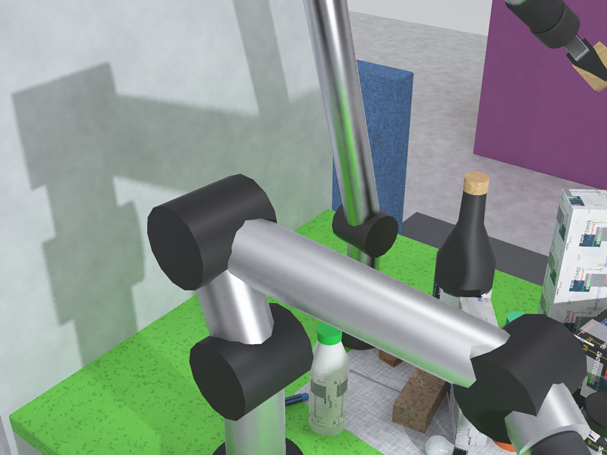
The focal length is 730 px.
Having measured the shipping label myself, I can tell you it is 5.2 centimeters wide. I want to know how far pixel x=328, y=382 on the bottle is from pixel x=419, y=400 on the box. Estimated: 13.6 centimeters.
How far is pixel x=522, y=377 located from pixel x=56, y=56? It's about 61.9 centimeters.
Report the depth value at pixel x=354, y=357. The camera is 106.2 centimeters from pixel x=354, y=357.
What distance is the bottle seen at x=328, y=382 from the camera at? Roughly 88.6 centimeters.
